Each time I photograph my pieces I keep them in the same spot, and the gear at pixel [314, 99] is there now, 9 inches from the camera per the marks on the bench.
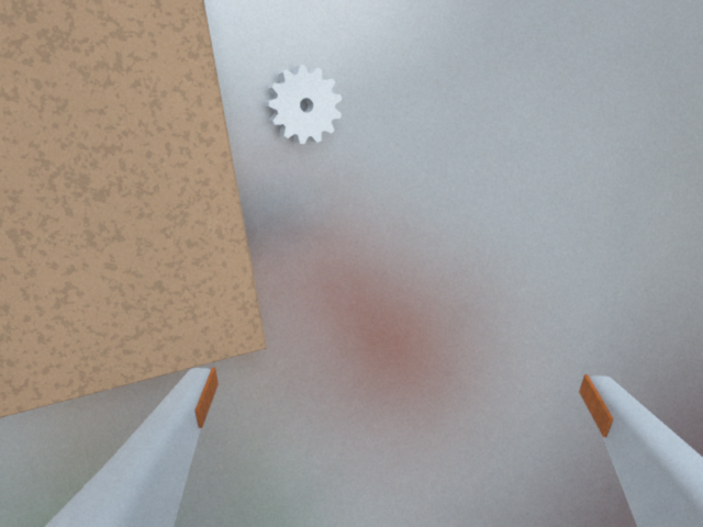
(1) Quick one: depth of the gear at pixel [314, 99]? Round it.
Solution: 9 inches.
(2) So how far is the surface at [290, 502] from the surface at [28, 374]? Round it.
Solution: Approx. 7 inches.
